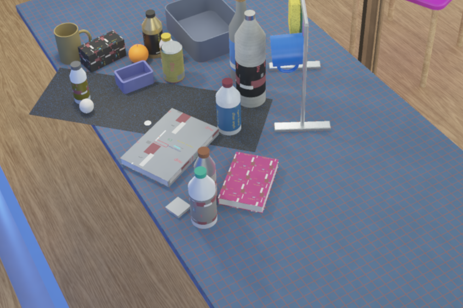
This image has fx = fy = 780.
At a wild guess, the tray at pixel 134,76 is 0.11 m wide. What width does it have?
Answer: I'd say 0.12 m.
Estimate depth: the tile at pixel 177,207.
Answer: Roughly 2.04 m.
